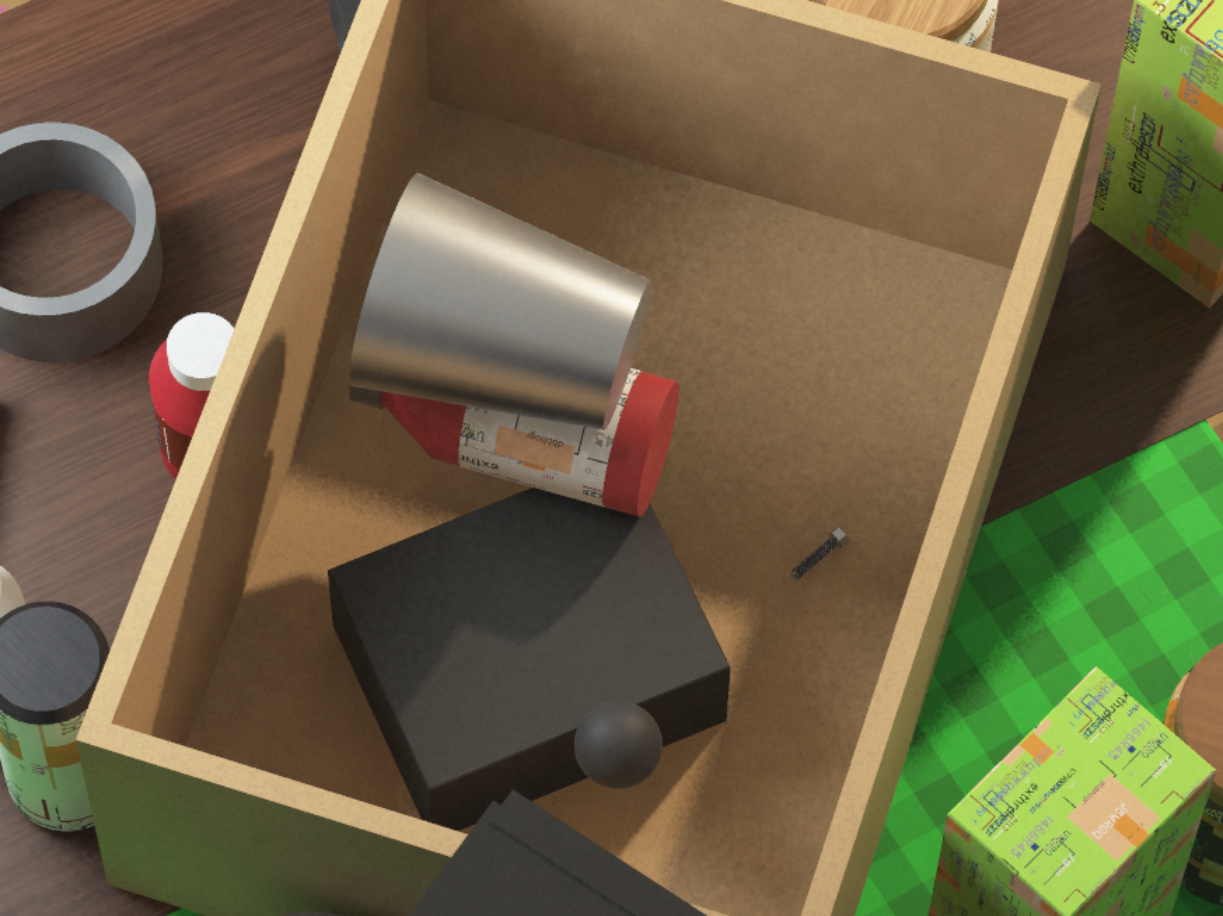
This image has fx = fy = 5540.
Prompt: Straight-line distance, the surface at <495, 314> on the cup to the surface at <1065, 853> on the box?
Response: About 1 ft

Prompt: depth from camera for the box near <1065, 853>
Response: About 7 ft

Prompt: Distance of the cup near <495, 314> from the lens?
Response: About 7.2 ft

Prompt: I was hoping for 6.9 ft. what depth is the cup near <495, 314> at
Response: About 7.2 ft

